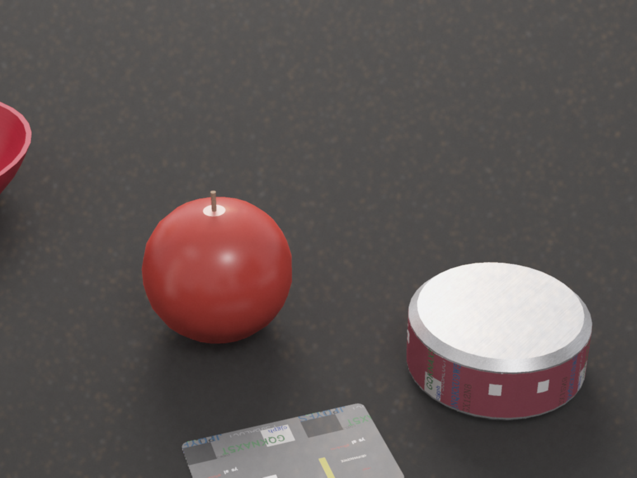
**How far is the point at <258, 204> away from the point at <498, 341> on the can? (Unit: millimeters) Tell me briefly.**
Looks like 217 millimetres.

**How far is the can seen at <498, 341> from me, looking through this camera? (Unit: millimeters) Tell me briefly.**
Close to 539 millimetres.

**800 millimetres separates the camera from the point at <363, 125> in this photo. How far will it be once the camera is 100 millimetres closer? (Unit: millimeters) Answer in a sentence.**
That comes to 700 millimetres.

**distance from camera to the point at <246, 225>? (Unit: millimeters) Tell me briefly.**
Depth: 570 millimetres.

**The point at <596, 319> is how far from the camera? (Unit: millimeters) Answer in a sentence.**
That's 615 millimetres.

